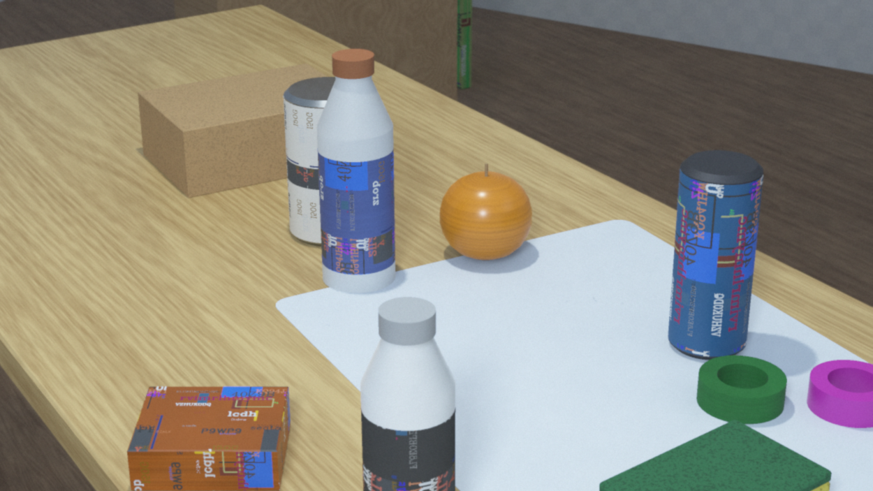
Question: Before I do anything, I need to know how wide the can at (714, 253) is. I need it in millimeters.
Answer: Maybe 52 millimeters.

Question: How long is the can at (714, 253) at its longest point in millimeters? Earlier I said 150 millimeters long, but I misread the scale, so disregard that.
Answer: It's 140 millimeters long.

